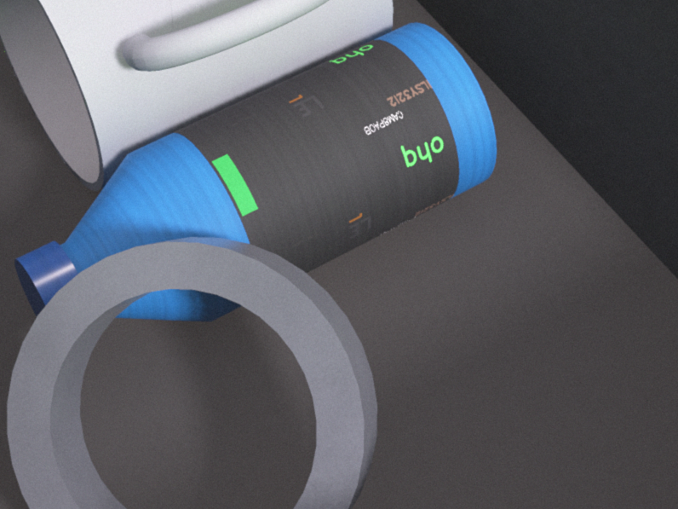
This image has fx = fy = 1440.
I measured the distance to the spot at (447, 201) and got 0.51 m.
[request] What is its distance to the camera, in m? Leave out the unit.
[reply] 0.51
